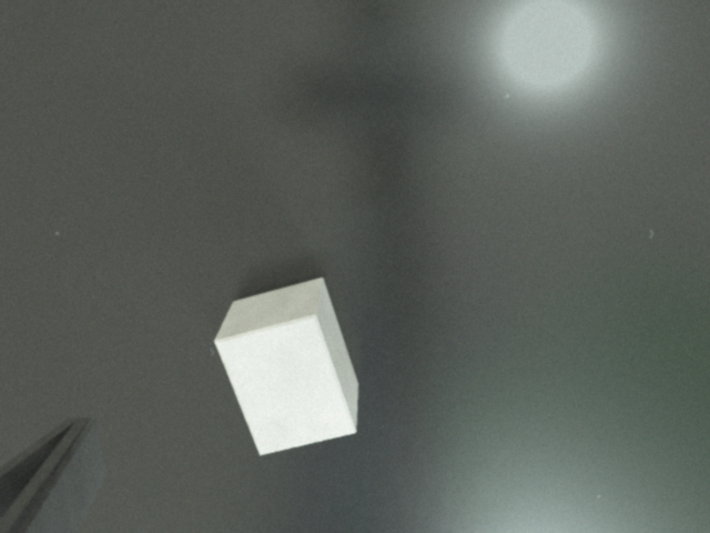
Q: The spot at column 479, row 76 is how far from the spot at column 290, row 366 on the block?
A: The distance is about 14.4 centimeters.
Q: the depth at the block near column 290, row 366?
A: I'd say 29.3 centimeters.
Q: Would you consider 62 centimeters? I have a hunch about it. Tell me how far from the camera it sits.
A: Approximately 29.3 centimeters.
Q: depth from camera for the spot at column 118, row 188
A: Close to 31.4 centimeters.
